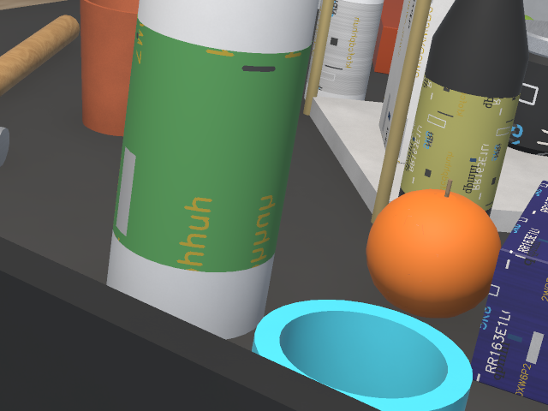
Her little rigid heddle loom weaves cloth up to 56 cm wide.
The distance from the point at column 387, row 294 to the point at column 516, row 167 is 29 cm.
